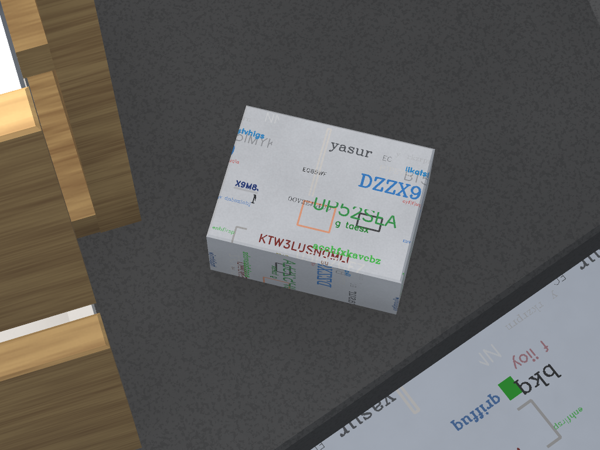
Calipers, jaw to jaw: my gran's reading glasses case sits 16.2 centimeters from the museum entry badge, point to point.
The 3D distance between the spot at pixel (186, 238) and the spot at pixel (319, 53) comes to 10 centimeters.
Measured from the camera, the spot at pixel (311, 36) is 68.3 centimeters away.
